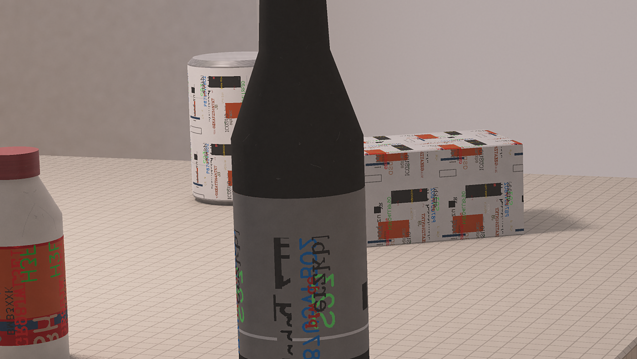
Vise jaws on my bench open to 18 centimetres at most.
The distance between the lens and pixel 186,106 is 606 centimetres.
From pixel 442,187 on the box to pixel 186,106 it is 475 centimetres.
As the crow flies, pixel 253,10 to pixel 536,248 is 506 centimetres.
